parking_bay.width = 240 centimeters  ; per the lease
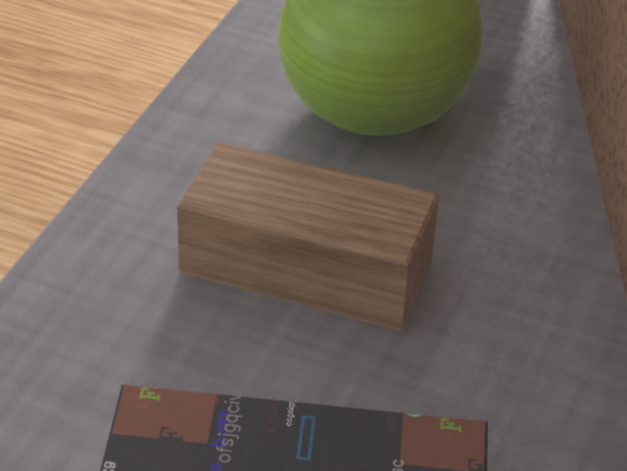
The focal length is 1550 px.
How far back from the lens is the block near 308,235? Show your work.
True size ≈ 7.1 cm
Edges: (180, 202), (428, 264)
Apparent size = √((428 − 180)² + (264 − 202)²) = 256 px
Depth = focal length × true size / apparent size = 1550 × 7.1 / 256 = 43.0 cm
